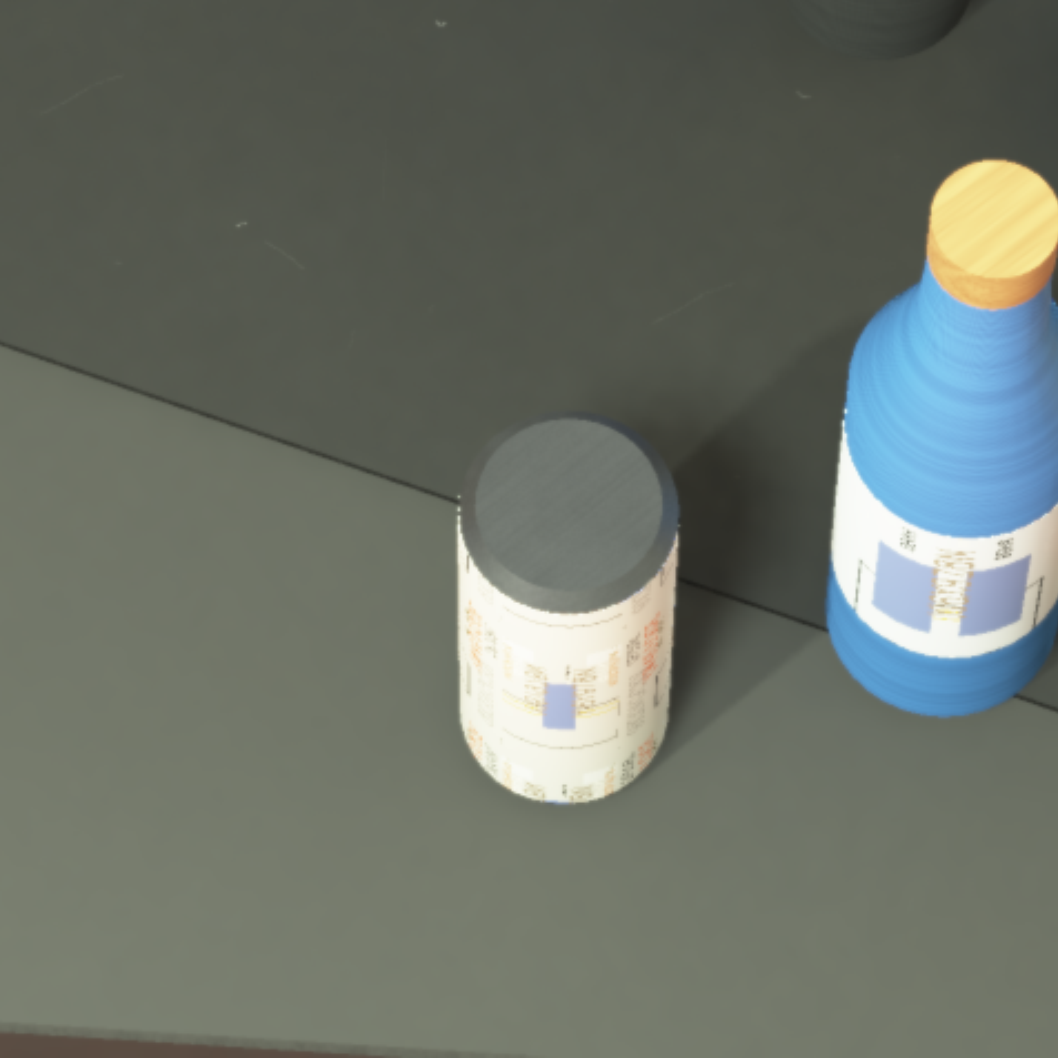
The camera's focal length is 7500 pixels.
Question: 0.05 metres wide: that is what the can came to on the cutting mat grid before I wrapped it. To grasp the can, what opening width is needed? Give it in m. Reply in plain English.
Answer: The can measures 0.05 metres across.

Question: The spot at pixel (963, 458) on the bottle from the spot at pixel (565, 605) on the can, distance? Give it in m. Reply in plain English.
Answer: From the spot at pixel (963, 458) on the bottle to the spot at pixel (565, 605) on the can it is 0.1 metres.

